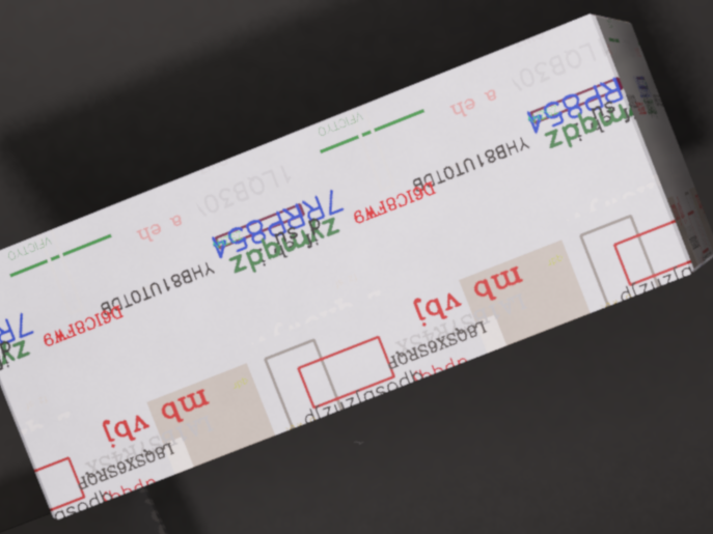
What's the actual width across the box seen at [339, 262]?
0.062 m
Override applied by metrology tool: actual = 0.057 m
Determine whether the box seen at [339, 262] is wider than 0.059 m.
no
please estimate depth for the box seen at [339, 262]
0.72 m
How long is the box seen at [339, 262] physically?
0.158 m
